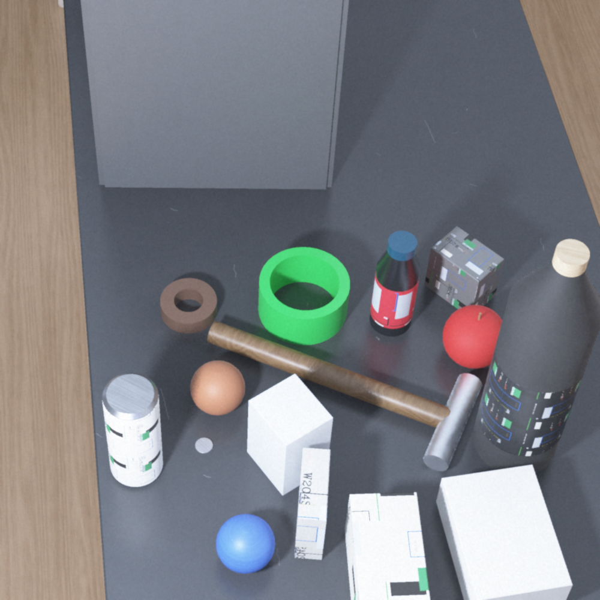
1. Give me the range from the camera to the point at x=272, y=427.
Estimated at 1.38 m.
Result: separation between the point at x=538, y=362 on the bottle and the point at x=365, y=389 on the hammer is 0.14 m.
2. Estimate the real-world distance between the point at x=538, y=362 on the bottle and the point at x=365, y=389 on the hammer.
0.14 m
